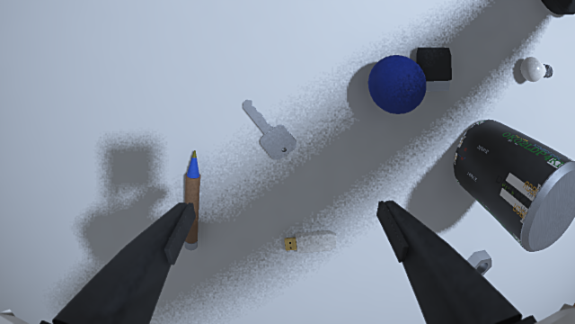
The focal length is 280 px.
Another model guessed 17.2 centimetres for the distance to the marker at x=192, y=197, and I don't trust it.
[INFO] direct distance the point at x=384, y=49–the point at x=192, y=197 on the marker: 19.8 centimetres.
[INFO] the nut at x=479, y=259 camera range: 26.3 centimetres.
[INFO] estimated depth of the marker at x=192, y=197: 22.6 centimetres.
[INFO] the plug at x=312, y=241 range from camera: 25 centimetres.
